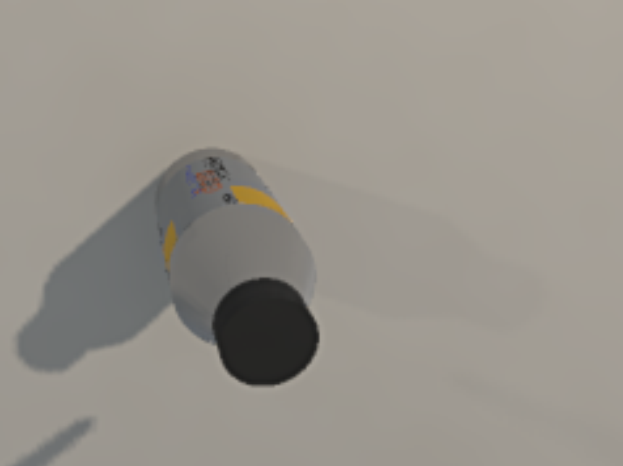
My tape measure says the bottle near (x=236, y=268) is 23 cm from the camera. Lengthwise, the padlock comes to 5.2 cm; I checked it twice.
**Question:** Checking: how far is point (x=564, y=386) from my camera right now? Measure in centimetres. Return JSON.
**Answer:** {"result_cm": 46.4}

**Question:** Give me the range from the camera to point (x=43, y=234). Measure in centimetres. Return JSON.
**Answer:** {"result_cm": 32.2}

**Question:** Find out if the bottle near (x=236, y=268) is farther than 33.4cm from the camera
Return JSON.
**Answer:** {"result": false}

